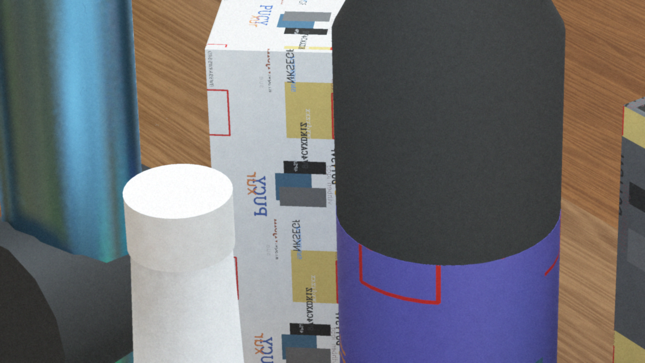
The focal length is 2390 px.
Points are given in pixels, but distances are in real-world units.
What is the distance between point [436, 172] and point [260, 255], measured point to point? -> ~0.21 m
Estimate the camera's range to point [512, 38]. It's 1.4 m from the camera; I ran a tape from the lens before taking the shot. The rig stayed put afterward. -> 1.4 m
